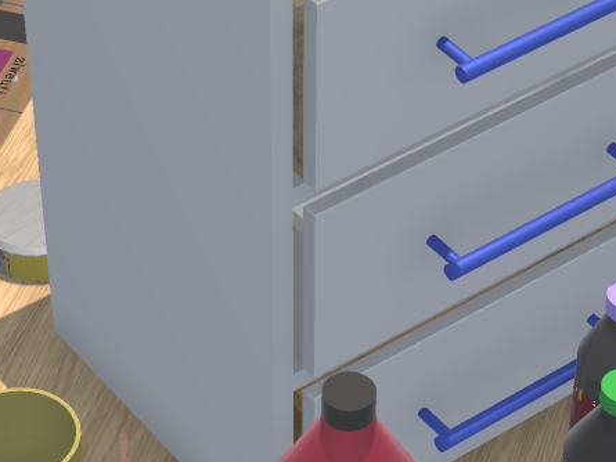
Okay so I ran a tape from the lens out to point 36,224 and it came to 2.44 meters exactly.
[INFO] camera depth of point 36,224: 2.44 meters.
